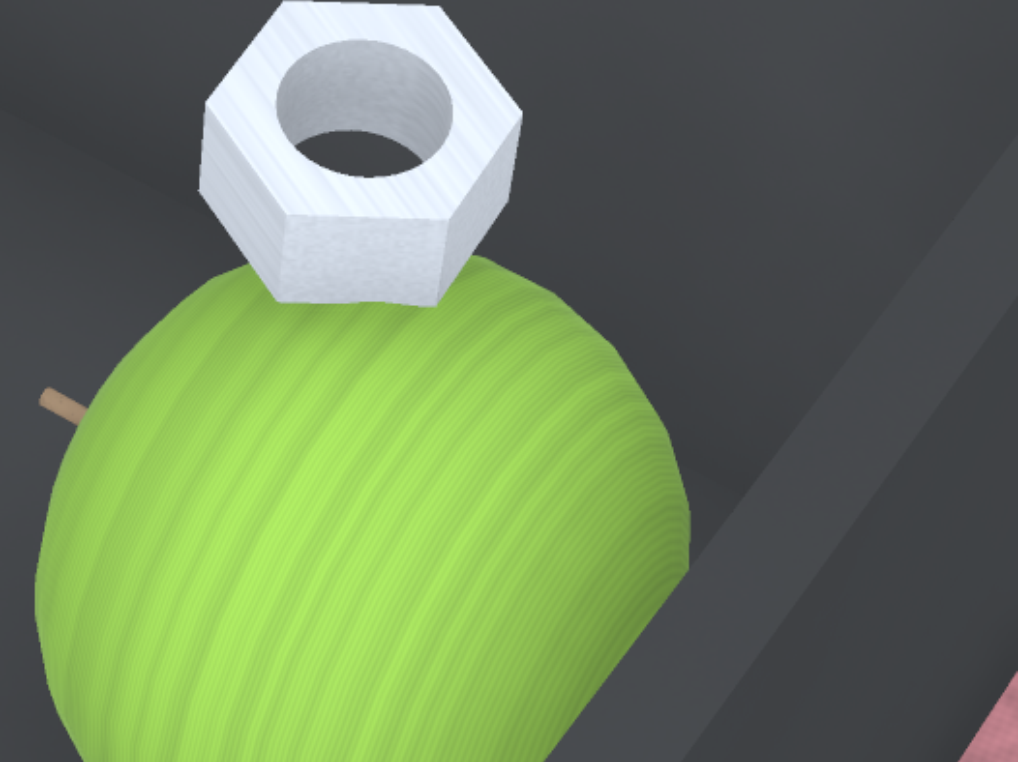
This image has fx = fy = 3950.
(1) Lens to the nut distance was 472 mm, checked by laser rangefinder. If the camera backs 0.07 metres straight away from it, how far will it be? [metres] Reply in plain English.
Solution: That would be 0.542 metres.
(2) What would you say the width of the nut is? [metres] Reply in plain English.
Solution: Edge to edge, the nut spans 0.036 metres.
